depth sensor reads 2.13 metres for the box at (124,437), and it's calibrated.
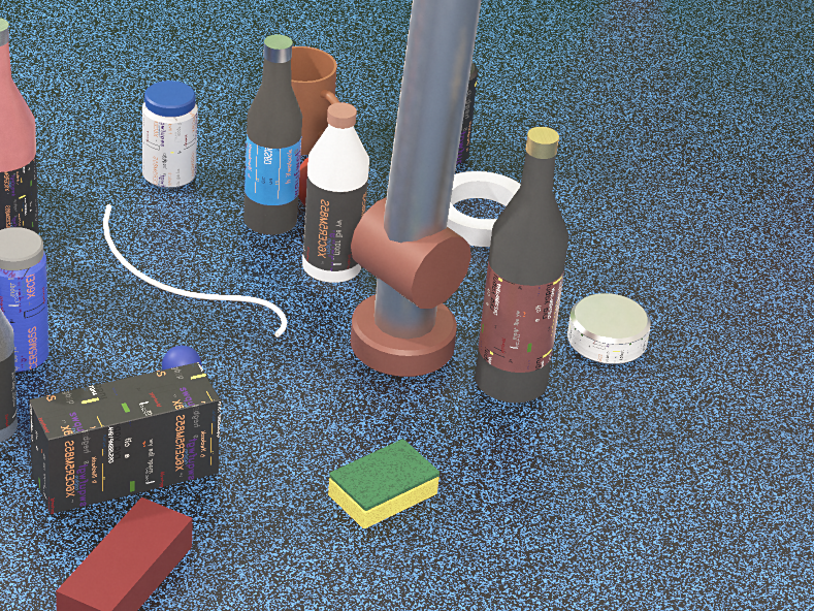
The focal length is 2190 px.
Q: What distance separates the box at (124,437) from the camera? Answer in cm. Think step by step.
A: Depth = 213.0 cm (given)
Answer: 213.0 cm
